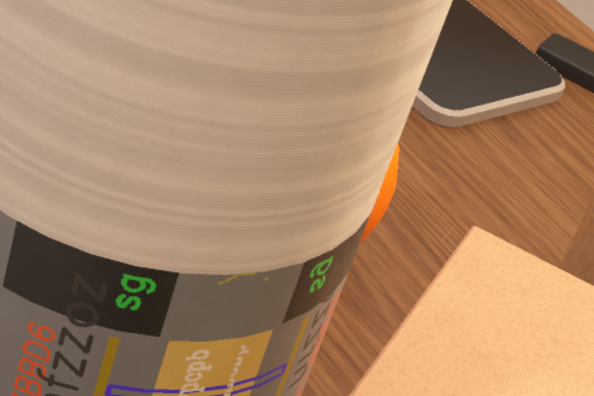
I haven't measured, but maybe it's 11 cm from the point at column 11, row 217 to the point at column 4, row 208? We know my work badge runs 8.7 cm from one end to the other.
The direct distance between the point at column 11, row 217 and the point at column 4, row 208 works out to 0.2 cm.
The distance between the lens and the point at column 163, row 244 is 25.9 cm.
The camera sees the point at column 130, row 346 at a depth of 27.2 cm.
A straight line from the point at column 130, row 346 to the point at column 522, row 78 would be 40.6 cm long.
